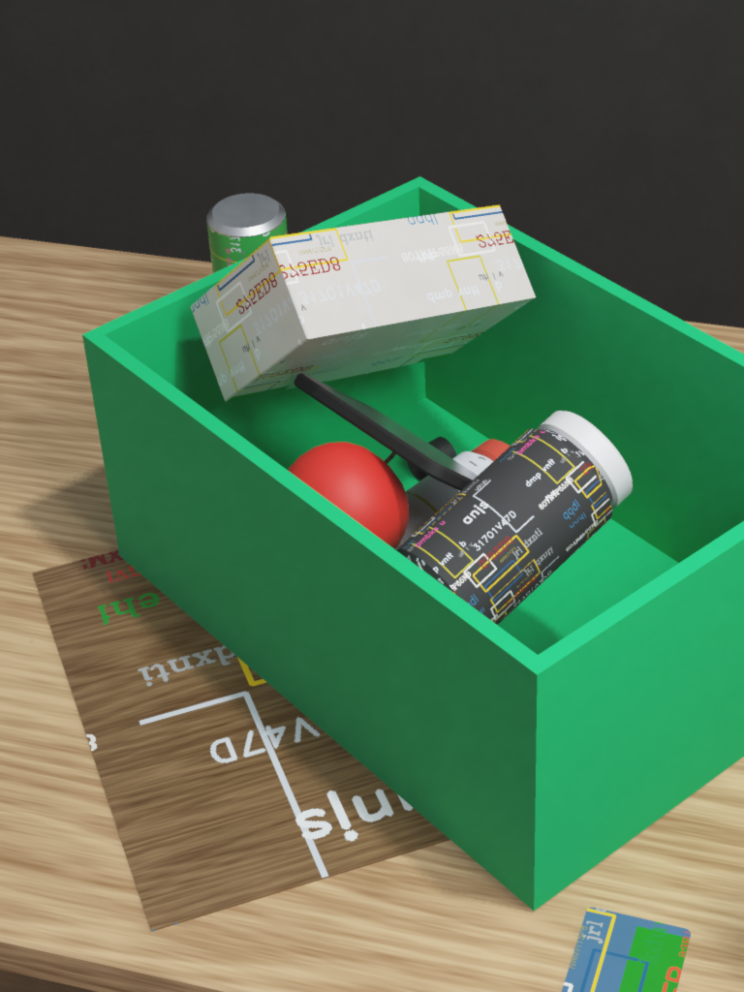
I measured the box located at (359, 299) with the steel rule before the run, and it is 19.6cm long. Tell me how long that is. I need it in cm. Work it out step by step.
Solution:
Real size ≈ 19.6 cm (given)
Answer: 19.6 cm
